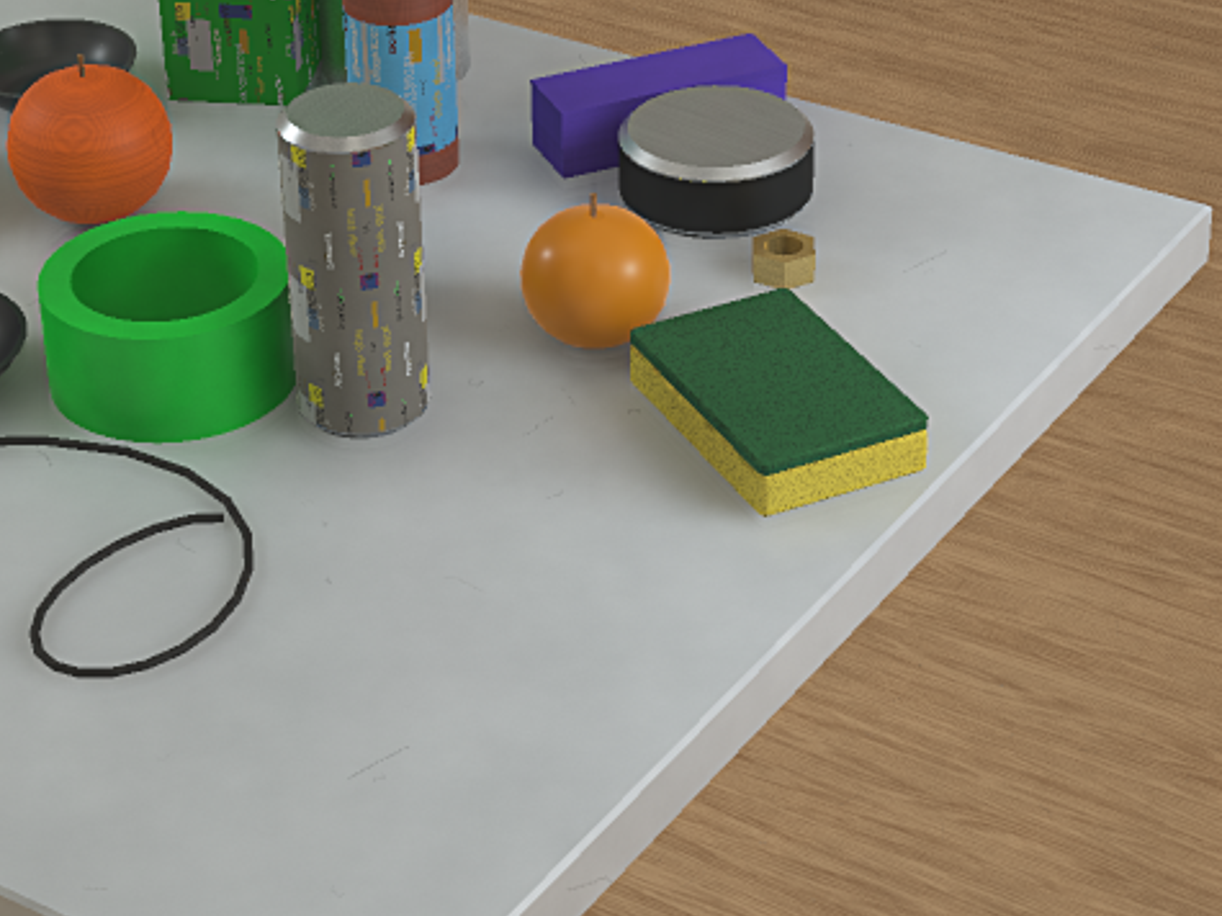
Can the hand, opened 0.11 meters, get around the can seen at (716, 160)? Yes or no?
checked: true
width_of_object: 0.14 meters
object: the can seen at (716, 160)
No
